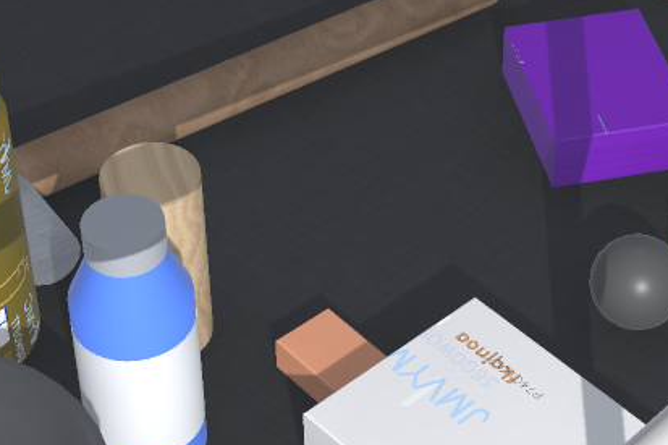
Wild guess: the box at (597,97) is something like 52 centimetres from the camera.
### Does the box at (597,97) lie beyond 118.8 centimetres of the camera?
No

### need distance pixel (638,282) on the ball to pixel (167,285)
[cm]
Approximately 20.1 centimetres

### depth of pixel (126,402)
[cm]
Approximately 75.1 centimetres

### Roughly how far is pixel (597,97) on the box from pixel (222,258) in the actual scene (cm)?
Approximately 18.5 centimetres

